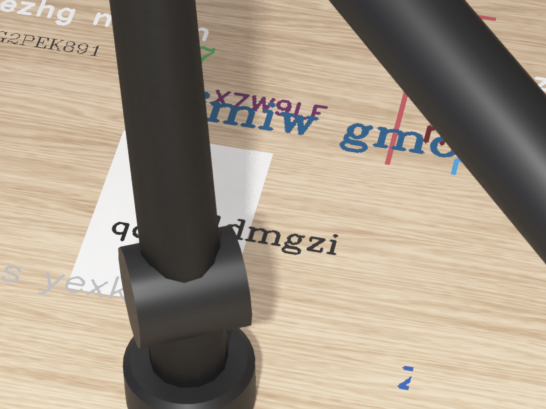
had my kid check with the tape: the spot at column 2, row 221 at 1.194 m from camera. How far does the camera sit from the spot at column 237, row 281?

The camera is 1.045 m from the spot at column 237, row 281.

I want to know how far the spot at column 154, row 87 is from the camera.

It's 0.987 m away.

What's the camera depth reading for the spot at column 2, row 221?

From what you told me, 1.194 m.

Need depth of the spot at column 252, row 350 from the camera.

That's 1.105 m.

